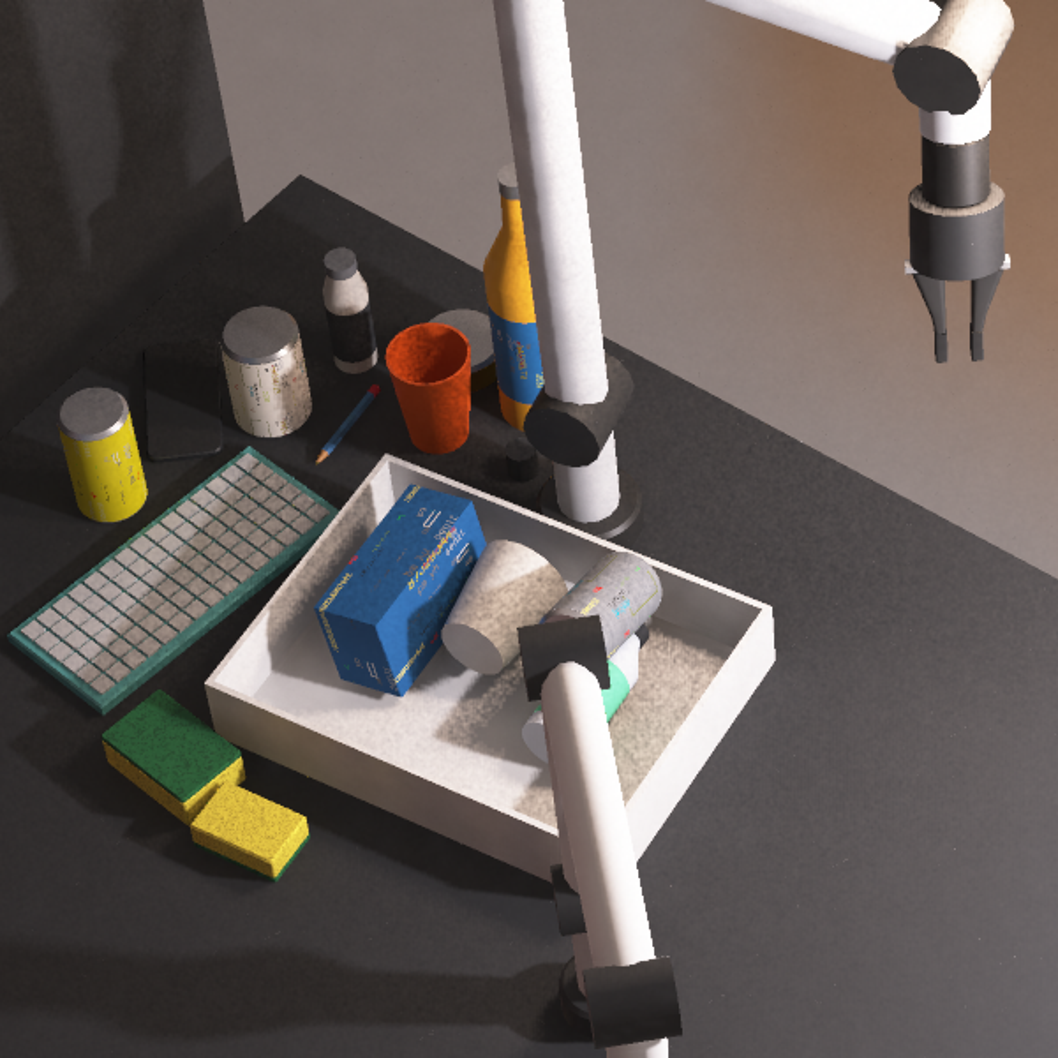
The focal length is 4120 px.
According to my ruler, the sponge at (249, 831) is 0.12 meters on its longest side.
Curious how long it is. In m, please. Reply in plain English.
From what you told me, 0.12 meters.
